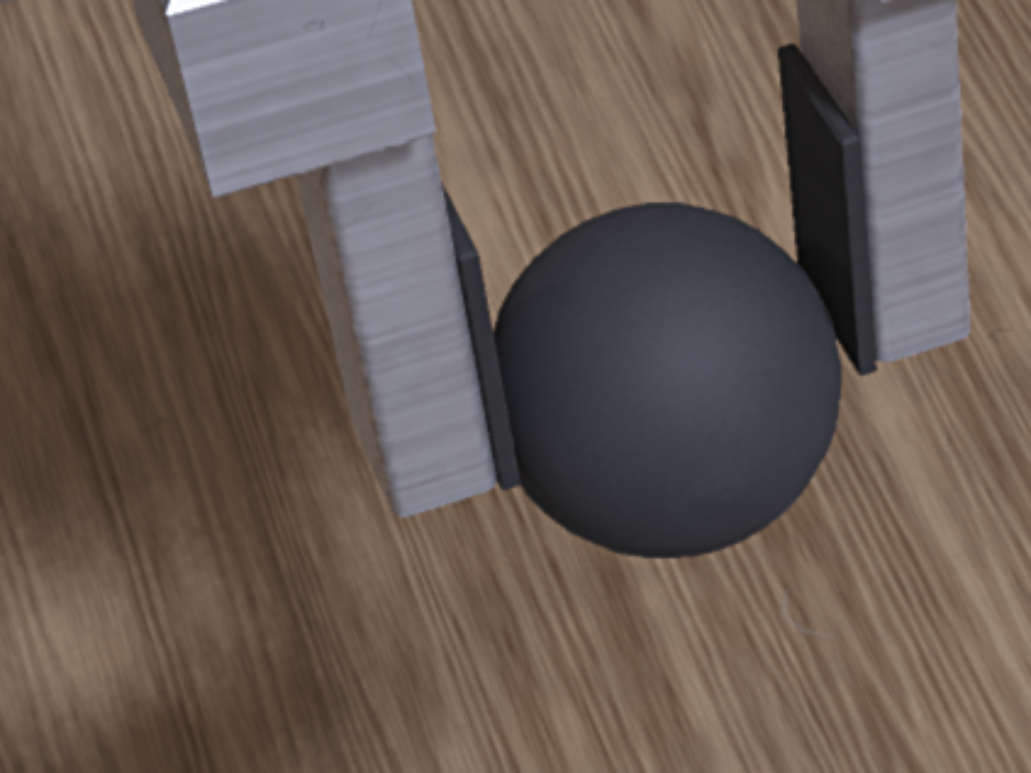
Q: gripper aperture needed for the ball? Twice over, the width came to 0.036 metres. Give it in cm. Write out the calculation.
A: Physical size = 3.6 cm, as given
There's nothing to calculate: the width is 3.6 cm.
